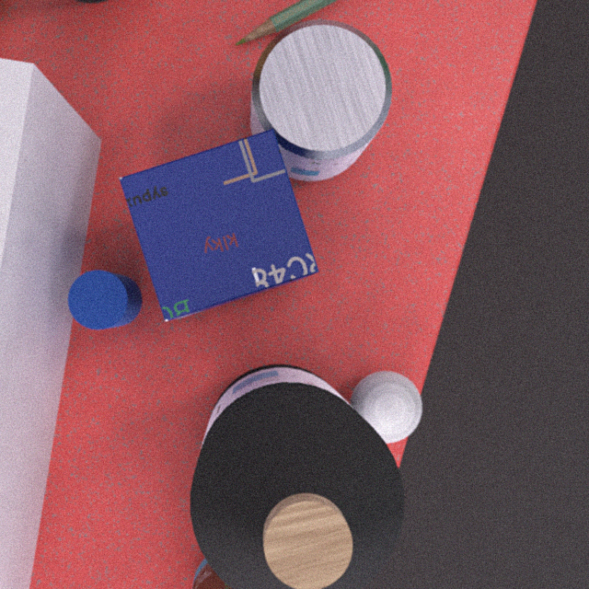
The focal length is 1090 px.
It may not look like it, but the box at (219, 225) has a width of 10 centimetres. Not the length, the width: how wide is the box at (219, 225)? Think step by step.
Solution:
Actual size ≈ 10.0 cm (given)
No estimate is needed, so the answer is 10.0 cm.
